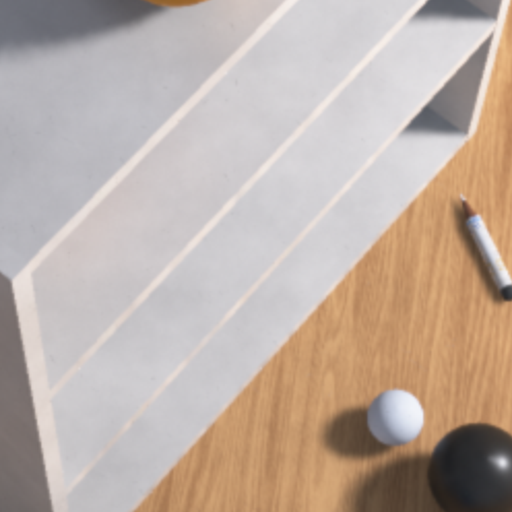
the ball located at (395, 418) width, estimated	4 cm
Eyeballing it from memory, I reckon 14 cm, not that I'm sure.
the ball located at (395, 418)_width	4 cm
